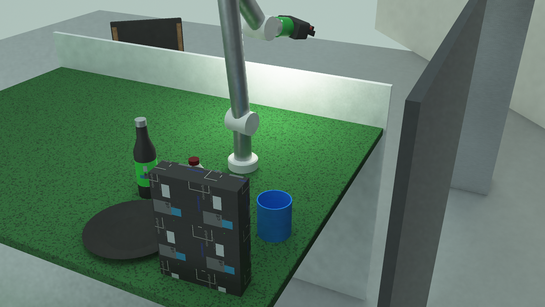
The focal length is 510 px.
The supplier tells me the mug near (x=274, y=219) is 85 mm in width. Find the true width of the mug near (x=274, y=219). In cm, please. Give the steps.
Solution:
Actual size = 8.5 cm (as stated)
So the width is 8.5 cm.
